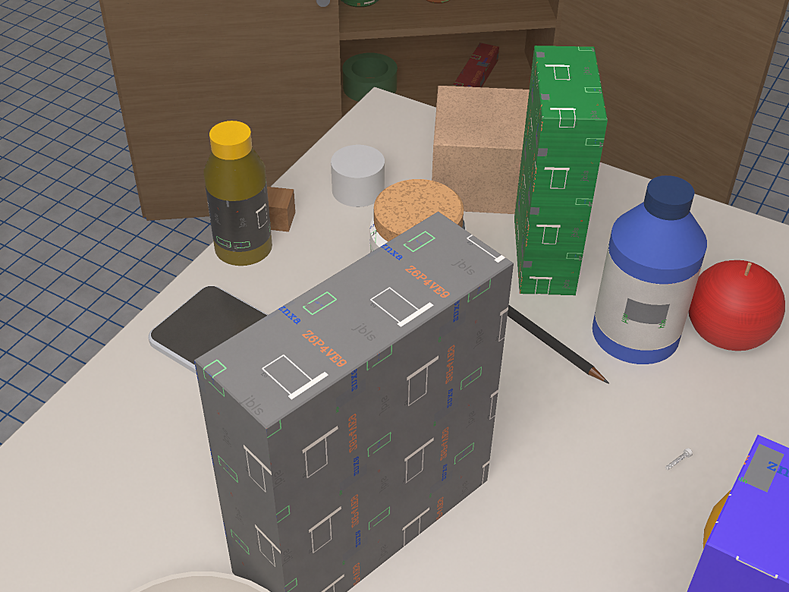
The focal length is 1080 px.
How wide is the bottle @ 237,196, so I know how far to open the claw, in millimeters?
Looks like 45 millimeters.
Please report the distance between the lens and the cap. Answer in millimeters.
Around 879 millimeters.
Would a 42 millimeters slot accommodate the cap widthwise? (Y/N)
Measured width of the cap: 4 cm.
Y
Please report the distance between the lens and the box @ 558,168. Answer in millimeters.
690 millimeters.
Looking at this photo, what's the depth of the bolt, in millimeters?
The camera is 666 millimeters from the bolt.
